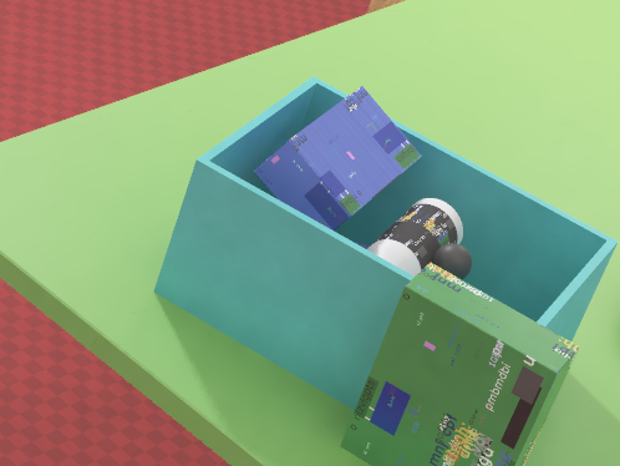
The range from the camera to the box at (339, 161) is 2.1 m.
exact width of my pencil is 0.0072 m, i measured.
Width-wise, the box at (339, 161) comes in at 0.1 m.
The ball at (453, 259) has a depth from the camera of 2.1 m.
